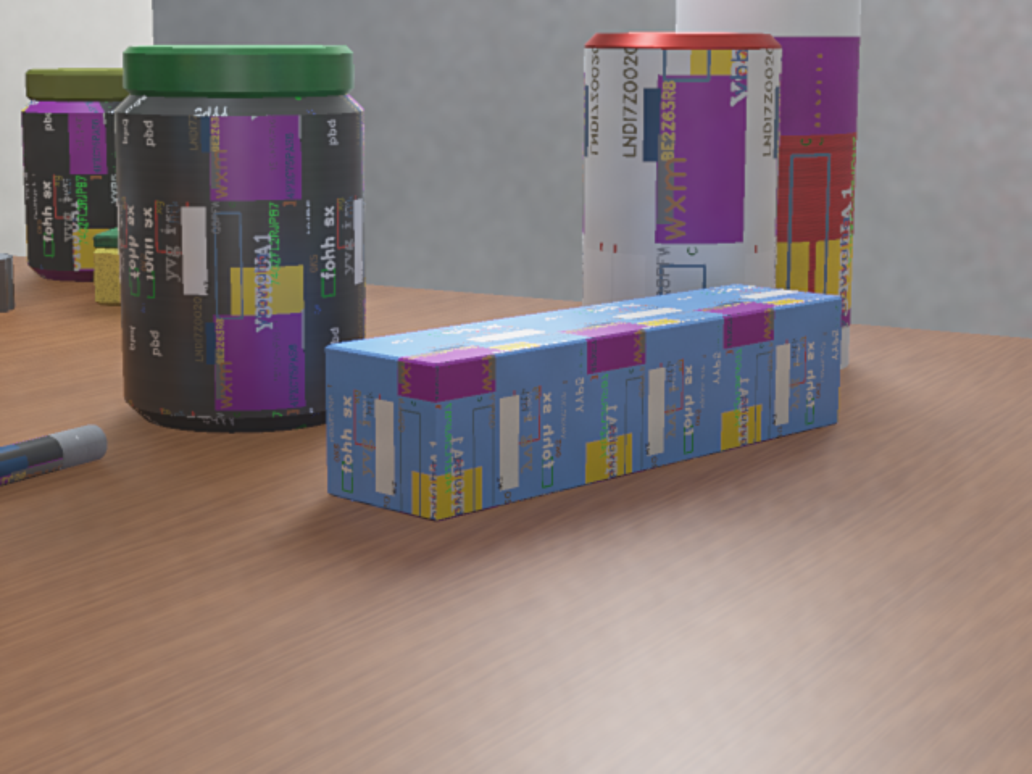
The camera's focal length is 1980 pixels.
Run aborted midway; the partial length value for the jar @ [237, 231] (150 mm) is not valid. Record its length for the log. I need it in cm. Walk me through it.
Depth ≈ 60.0 cm
Opposite edges: (238, 46), (243, 433)
Size in pixels = sqrt((243 - 238)^2 + (433 - 46)^2) = 387 px
Actual size = depth * size in pixels / focal length = 60.0 * 387 / 1980 = 11.7 cm
